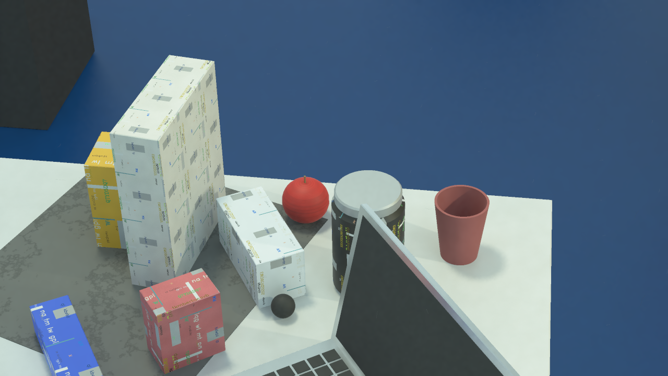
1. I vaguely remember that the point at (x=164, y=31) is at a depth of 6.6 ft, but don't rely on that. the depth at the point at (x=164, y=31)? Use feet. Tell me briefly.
The depth is 10.6 ft.
